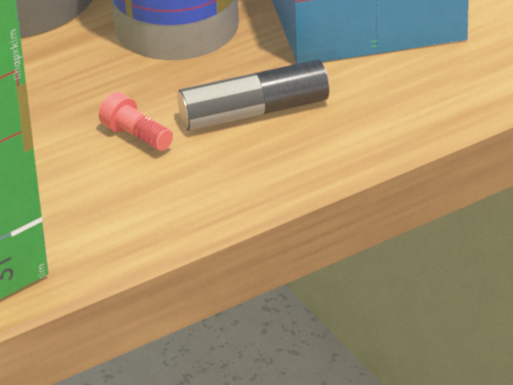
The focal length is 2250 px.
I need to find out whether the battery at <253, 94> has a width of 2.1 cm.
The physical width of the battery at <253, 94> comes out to 1.4 cm.
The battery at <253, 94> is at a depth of 75.5 cm.
